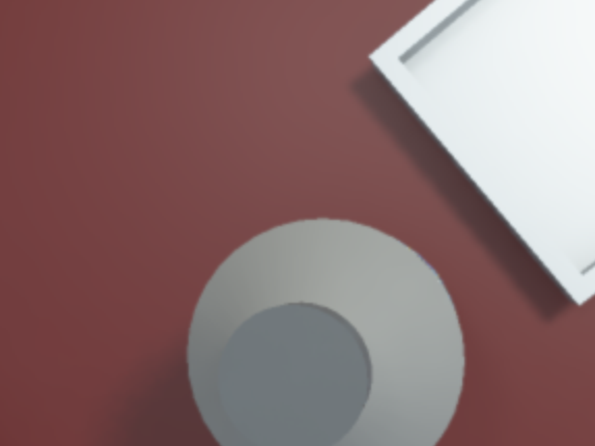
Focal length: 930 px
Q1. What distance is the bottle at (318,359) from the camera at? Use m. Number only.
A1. 0.184

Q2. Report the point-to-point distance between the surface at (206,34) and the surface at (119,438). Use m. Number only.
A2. 0.158

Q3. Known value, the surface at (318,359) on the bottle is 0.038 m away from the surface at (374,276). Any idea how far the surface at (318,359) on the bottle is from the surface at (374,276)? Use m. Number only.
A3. 0.038

